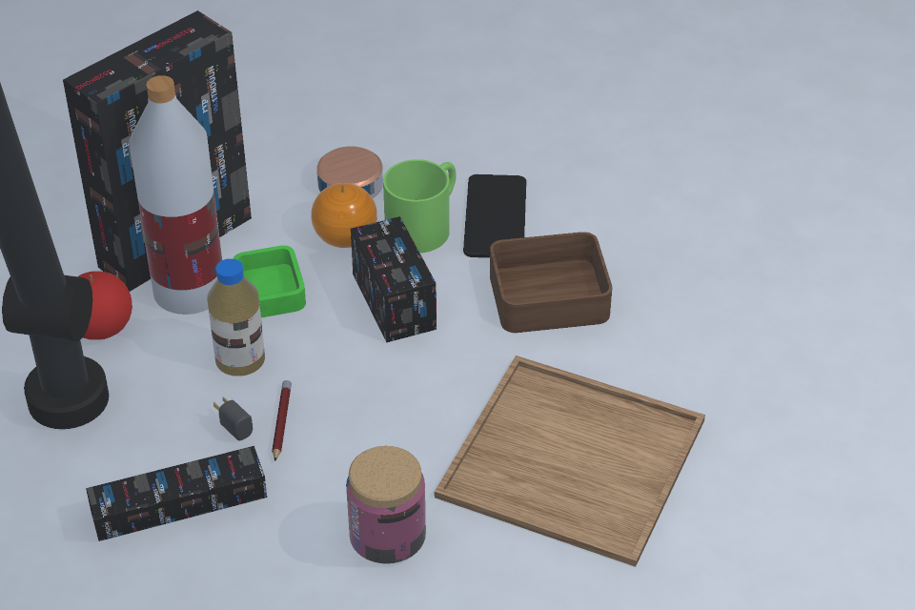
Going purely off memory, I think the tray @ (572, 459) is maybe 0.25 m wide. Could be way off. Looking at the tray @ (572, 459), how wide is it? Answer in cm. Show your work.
Depth ≈ 196.8 cm
Edge pixels: (475, 423), (670, 491)
Span in the image = √((670 − 475)² + (491 − 423)²) = 207 px
Focal length ≈ 1780 px
True span = depth × span in the image ÷ focal length = 196.8 × 207 ÷ 1780 = 22.9 cm
